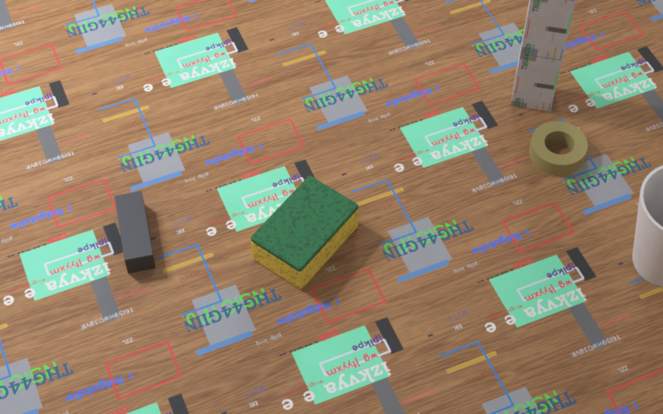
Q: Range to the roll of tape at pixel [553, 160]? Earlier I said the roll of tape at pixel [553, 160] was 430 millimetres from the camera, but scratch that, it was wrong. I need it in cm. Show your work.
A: Real size: about 5.9 cm
Edges: (530, 142), (585, 154)
Size in the image = sqrt((585 - 530)^2 + (154 - 142)^2) = 56 px
Focal length: about 1200 px
Depth = focal length * real size / size in the image = 1200 * 5.9 / 56 = 126.4 cm
